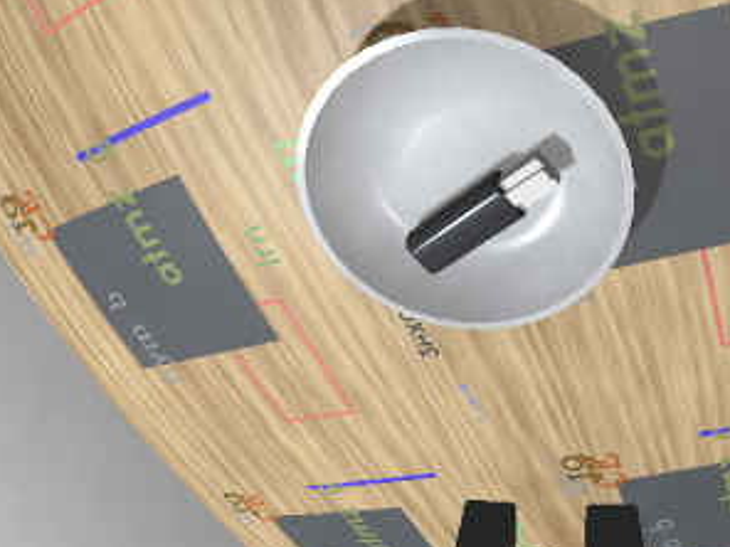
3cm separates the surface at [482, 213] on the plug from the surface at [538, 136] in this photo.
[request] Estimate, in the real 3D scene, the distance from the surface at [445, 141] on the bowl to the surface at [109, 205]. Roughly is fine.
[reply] ~15cm
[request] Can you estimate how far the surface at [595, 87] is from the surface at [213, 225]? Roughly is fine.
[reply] ~16cm
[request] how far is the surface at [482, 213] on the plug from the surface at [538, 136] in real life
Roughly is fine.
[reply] 3cm
